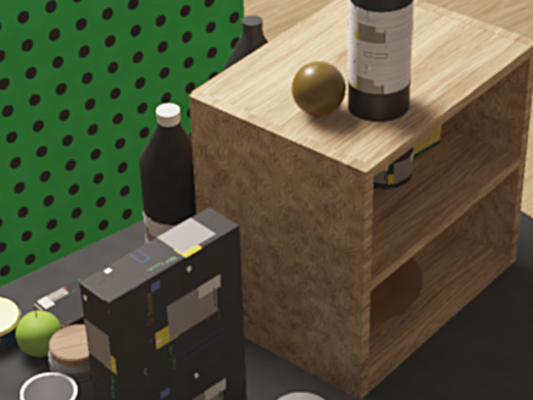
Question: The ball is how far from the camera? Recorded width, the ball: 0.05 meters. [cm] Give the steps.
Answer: True size ≈ 5.0 cm (your figure)
Edge pixels: (292, 88), (345, 88)
Size in the image = 345 - 292 = 53 px
Focal length ≈ 1490 px
Depth = focal length × true size / size in the image = 1490 × 5.0 / 53 = 140.6 cm
